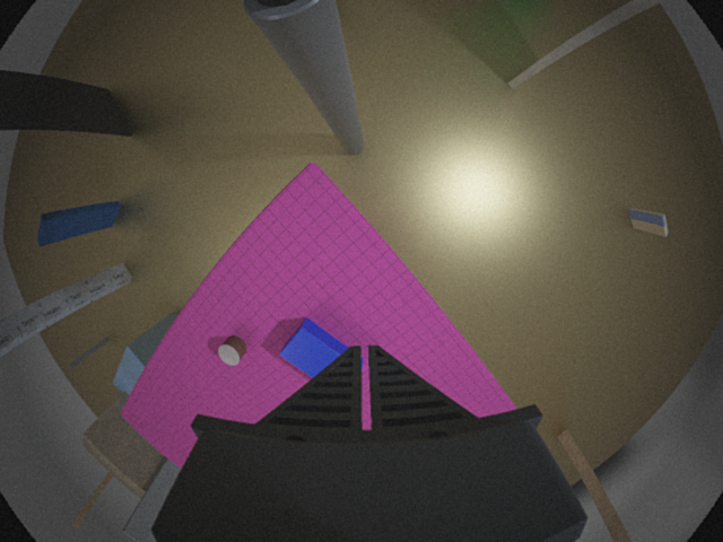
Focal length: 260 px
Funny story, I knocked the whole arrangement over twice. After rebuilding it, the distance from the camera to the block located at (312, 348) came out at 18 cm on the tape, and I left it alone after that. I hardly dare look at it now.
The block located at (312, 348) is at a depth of 18 cm.
